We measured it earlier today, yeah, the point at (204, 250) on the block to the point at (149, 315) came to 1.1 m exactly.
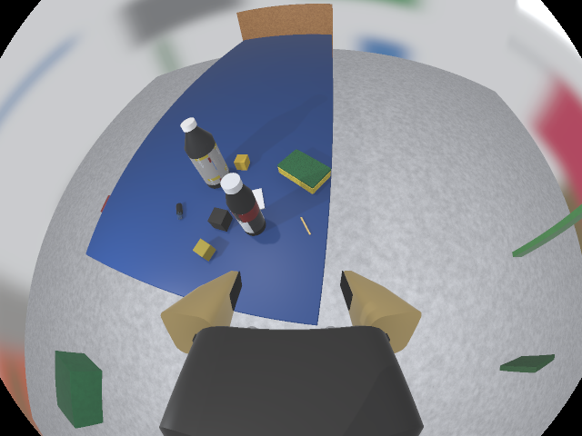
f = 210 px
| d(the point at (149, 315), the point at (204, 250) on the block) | 1.1 m. |
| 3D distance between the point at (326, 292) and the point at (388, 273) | 0.333 m. |
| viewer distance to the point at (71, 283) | 1.044 m. |
